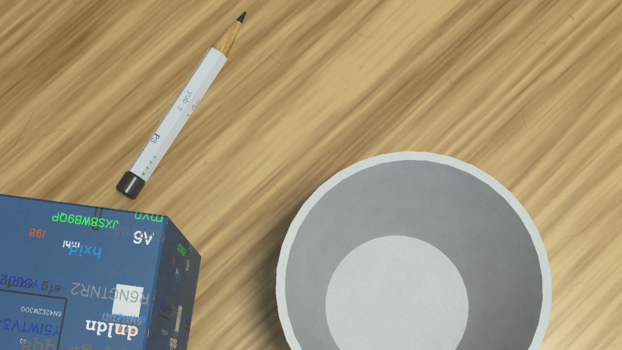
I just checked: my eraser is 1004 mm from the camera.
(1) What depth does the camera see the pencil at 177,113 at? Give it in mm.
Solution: About 413 mm.
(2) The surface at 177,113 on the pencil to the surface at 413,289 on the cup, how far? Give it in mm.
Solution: About 120 mm.
